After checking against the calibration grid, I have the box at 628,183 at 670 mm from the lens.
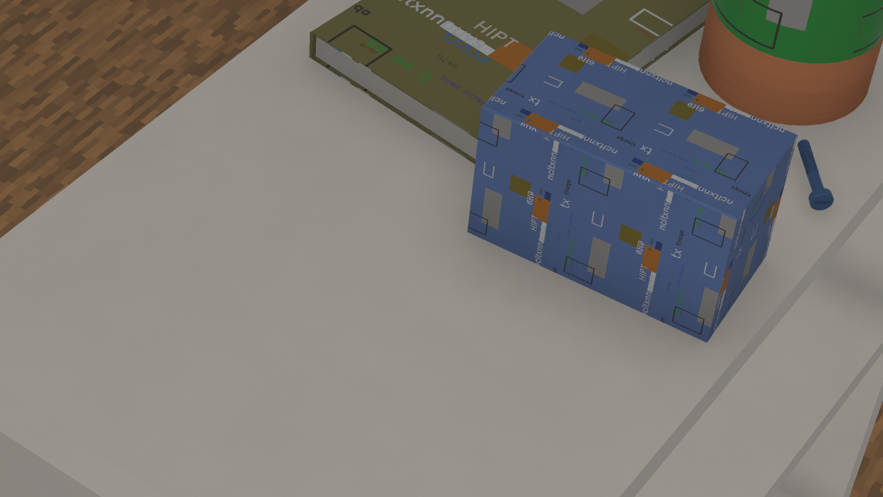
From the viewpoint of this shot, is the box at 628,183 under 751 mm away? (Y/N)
Y
